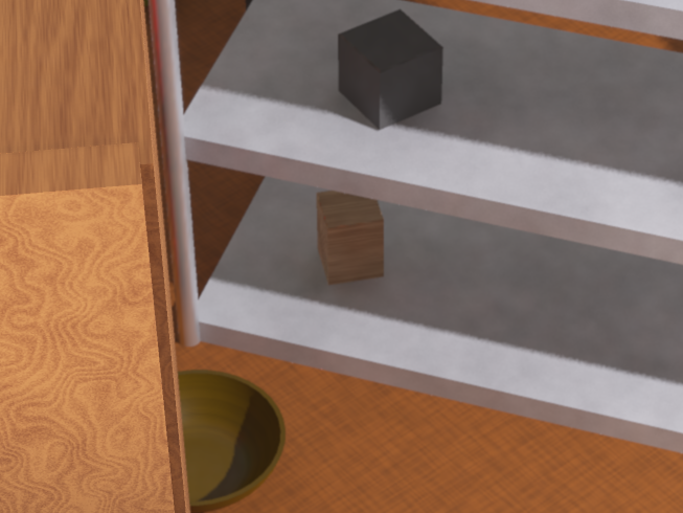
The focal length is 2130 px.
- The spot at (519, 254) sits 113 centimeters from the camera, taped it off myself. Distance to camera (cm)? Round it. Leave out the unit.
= 113
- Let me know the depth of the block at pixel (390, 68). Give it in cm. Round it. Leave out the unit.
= 99
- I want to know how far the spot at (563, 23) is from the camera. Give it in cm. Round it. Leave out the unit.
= 130
